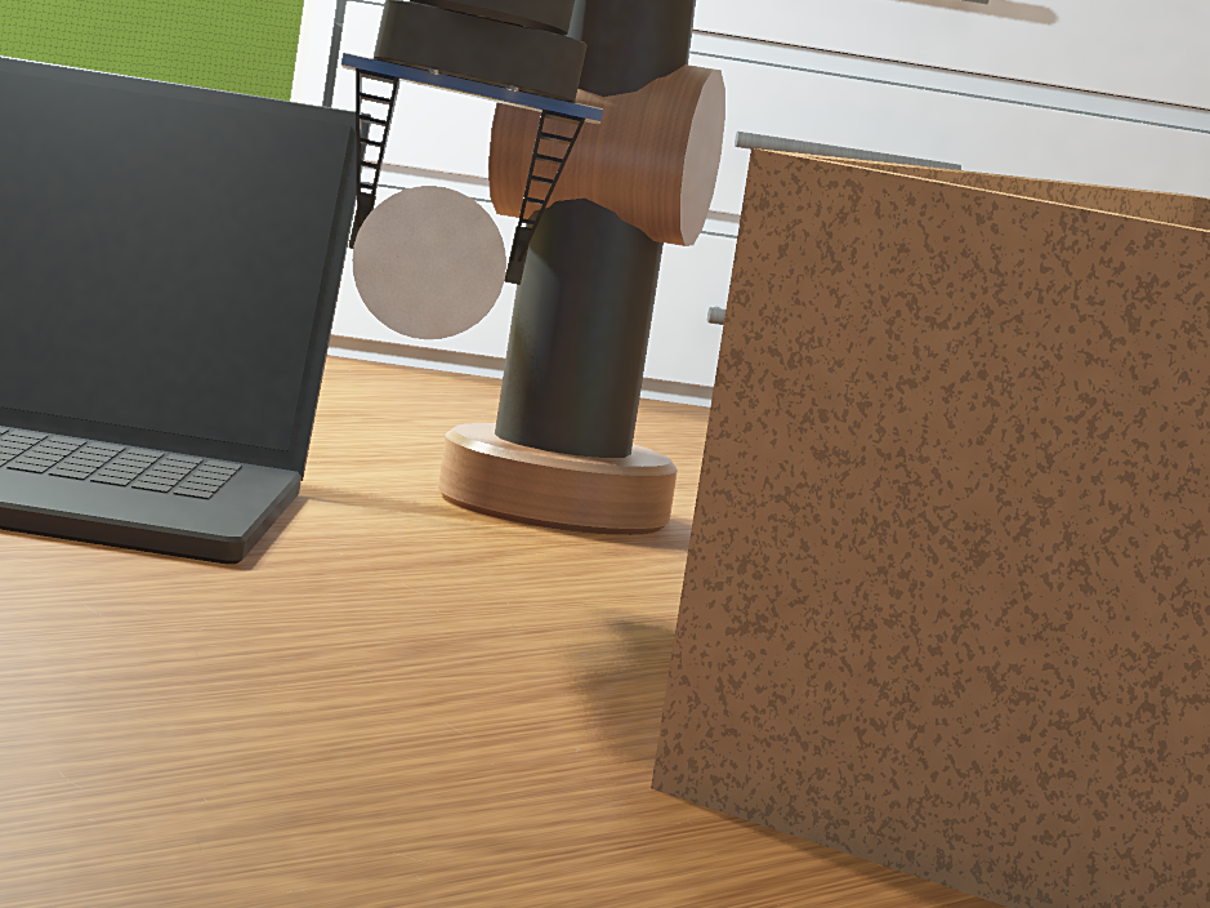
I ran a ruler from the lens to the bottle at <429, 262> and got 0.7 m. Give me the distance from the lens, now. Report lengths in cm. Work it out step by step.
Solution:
Distance ≈ 70.0 cm (as stated)
Answer: 70.0 cm
